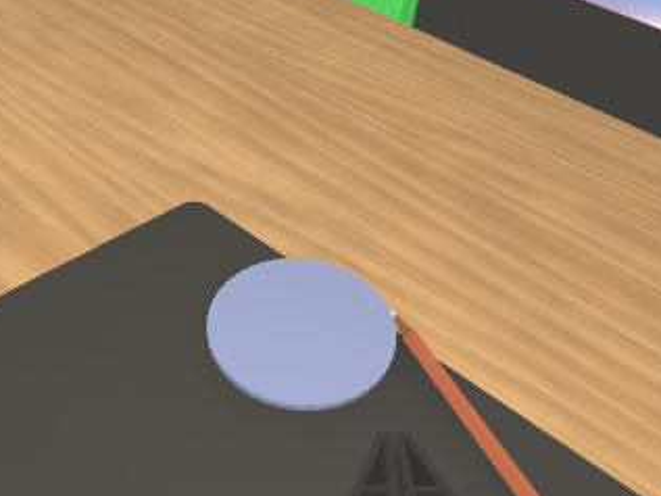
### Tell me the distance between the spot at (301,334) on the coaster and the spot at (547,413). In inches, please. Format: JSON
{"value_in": 4.9}

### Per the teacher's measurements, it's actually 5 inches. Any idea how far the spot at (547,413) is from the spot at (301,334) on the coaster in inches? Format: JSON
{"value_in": 5}

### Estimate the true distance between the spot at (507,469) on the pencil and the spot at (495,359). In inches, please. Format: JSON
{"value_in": 2.6}

